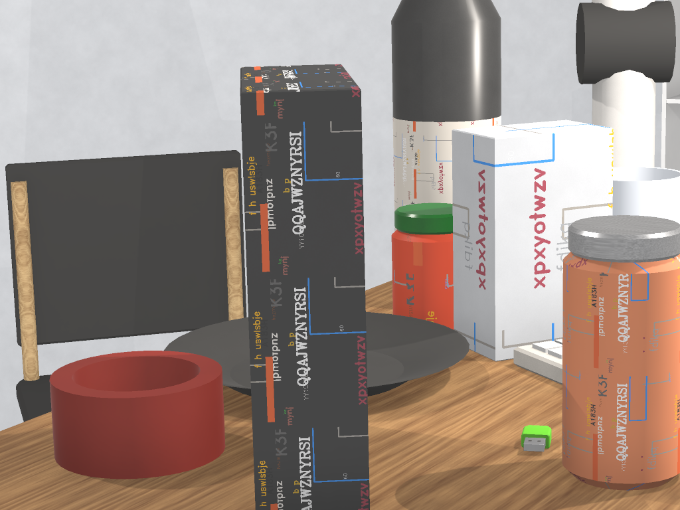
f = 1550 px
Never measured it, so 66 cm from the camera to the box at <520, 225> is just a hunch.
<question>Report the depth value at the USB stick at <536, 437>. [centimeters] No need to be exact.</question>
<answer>92</answer>
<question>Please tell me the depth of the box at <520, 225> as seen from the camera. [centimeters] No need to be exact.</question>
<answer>110</answer>
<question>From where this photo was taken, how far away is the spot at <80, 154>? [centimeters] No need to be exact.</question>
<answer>368</answer>
